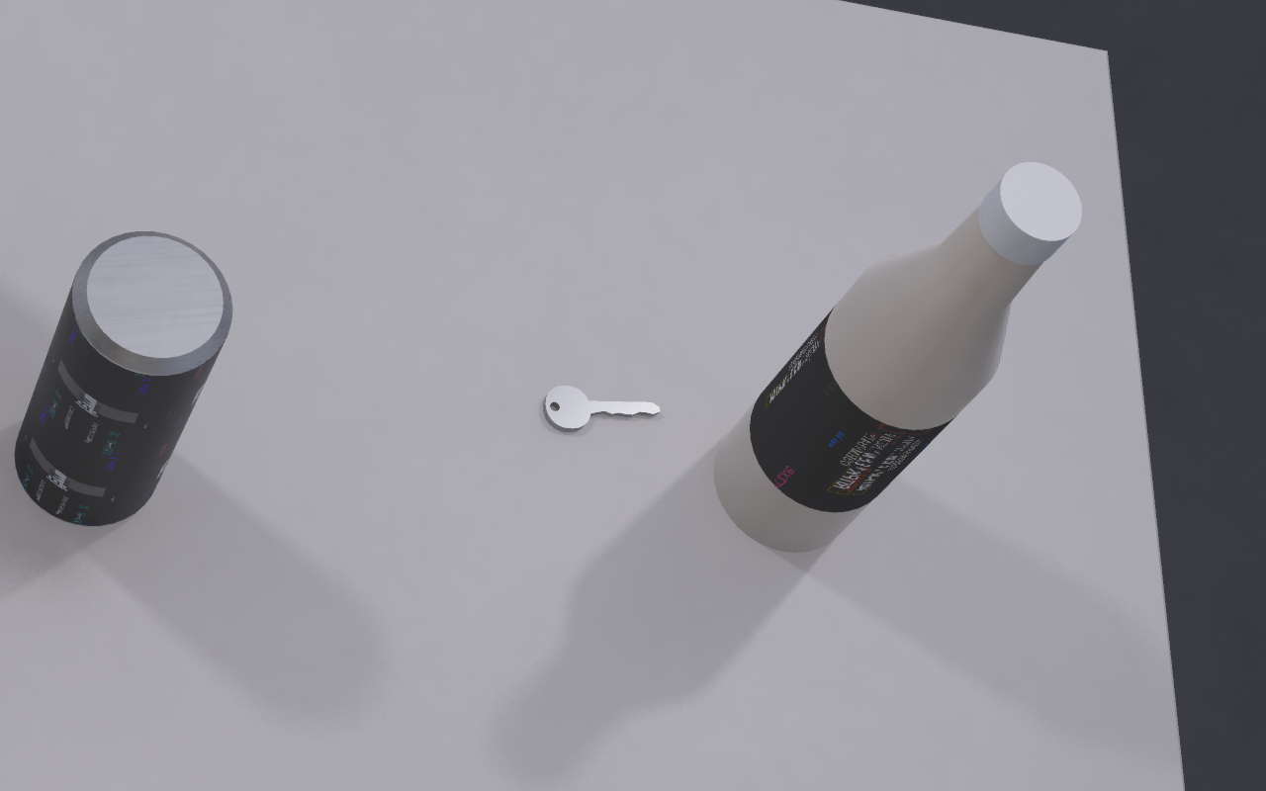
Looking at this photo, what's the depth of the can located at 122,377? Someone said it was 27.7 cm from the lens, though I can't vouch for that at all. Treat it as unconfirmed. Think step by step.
True size ≈ 5.2 cm
Opposite edges: (49, 346), (190, 412)
Size in pixels = sqrt((190 - 49)^2 + (412 - 346)^2) = 156 px
Focal length ≈ 2930 px
Depth = focal length * true size / size in pixels = 2930 * 5.2 / 156 = 97.7 cm
